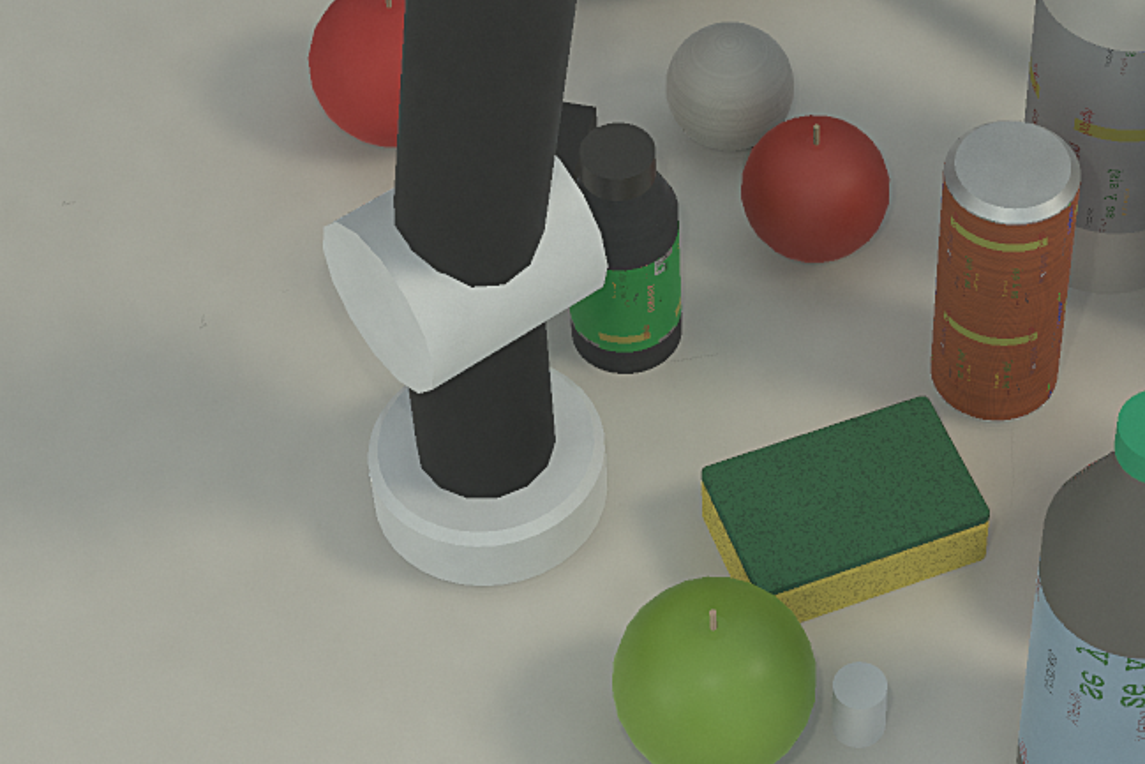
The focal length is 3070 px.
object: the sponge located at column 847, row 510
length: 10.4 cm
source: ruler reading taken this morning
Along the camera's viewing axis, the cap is 116.9 cm out.
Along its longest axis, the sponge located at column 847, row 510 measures 10.4 cm.
